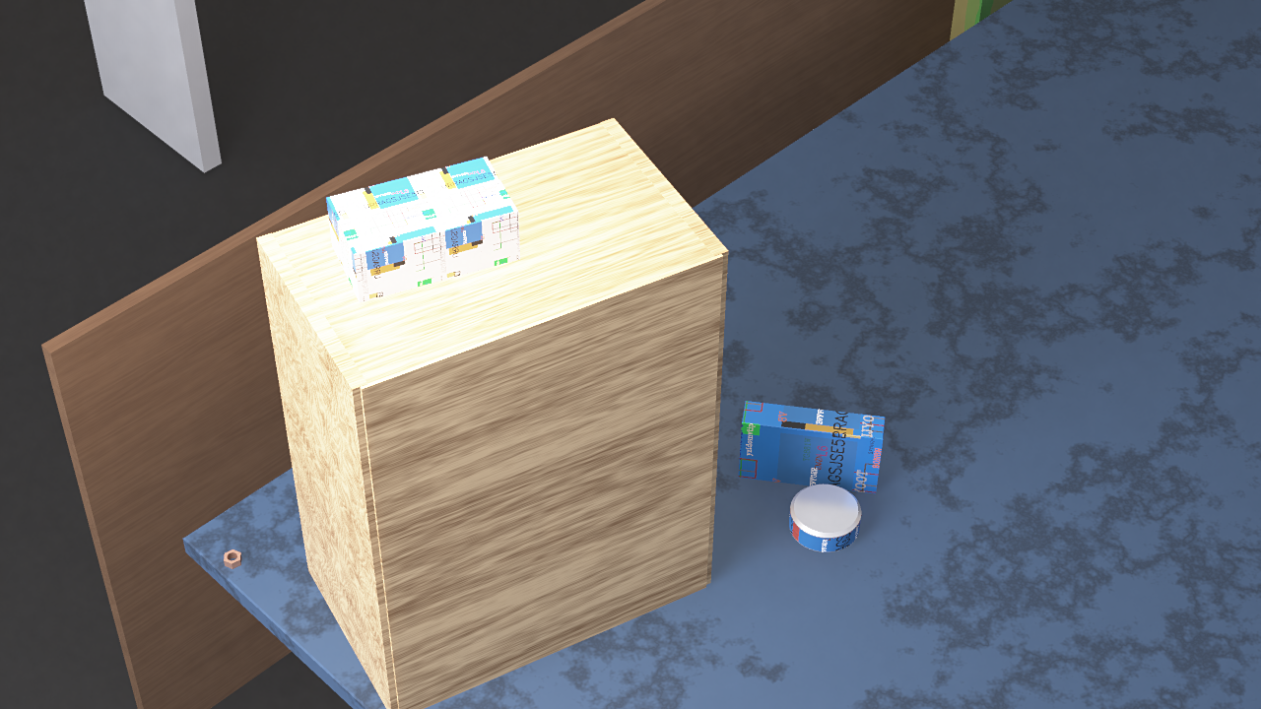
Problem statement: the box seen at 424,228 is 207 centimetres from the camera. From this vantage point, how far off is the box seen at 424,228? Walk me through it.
Distance: about 207.0 cm (given)
Answer: 207.0 cm
